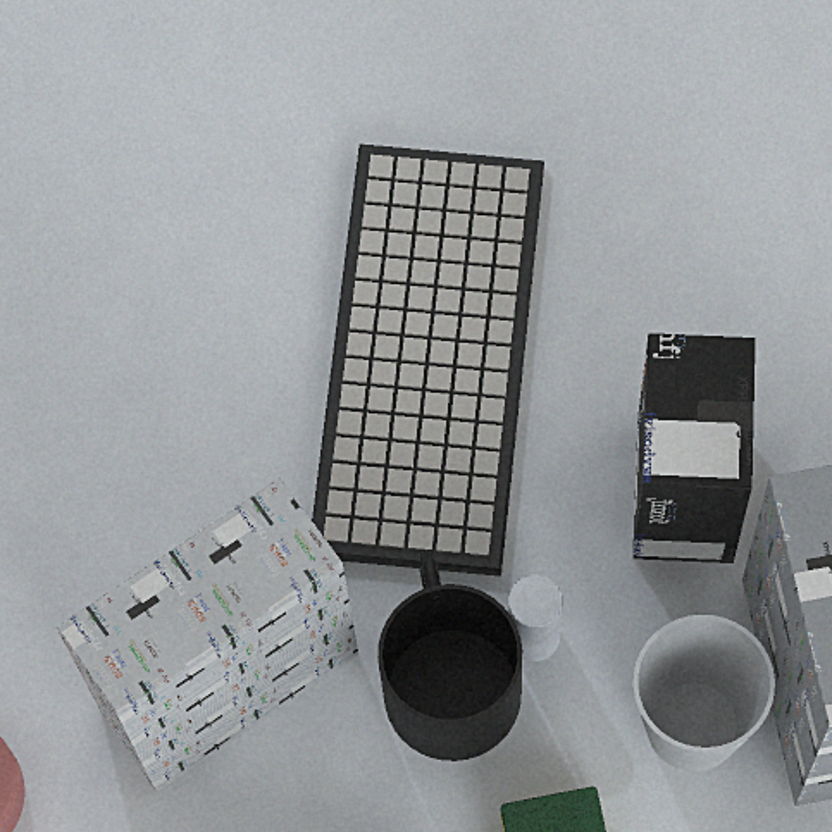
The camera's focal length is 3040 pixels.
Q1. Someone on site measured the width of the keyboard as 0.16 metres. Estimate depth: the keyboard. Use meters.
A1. 2.59

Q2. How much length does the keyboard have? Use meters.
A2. 0.37

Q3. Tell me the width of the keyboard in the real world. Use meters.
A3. 0.16

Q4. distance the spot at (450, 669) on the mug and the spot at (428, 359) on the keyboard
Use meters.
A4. 0.27

